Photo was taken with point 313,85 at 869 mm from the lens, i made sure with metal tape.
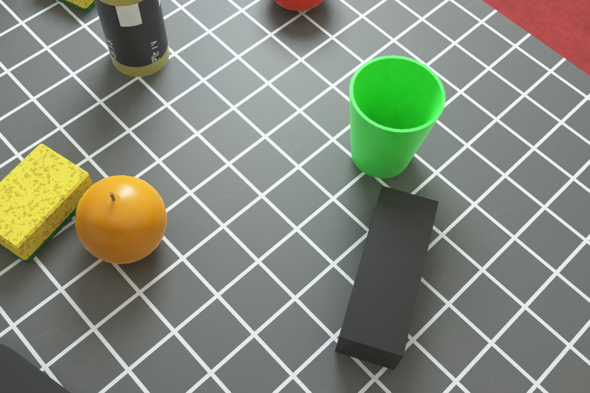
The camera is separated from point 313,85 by 869 mm.
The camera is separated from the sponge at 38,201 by 722 mm.
